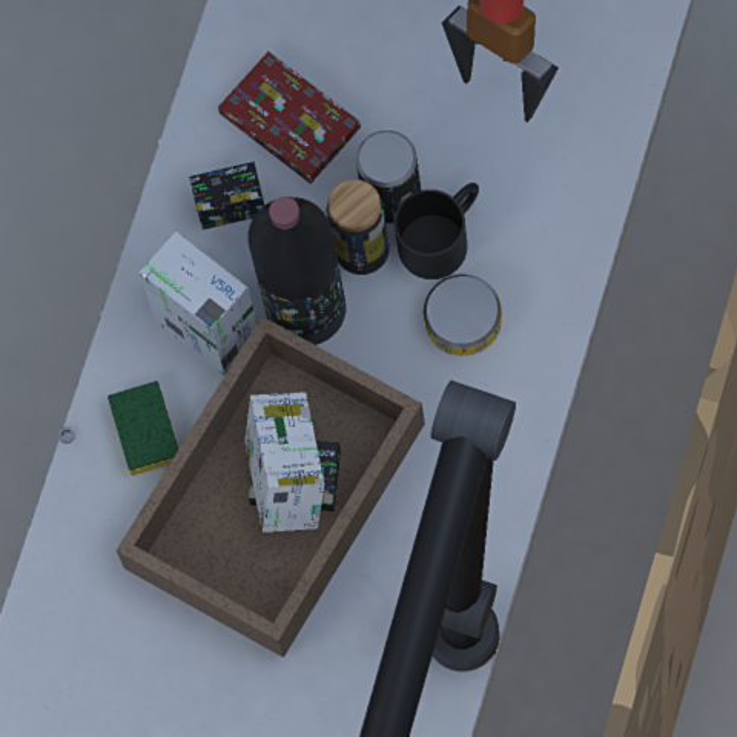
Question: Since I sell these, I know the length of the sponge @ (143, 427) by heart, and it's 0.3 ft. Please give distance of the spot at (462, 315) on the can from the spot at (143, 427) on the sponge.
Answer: 1.2 ft

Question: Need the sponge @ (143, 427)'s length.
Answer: 0.3 ft

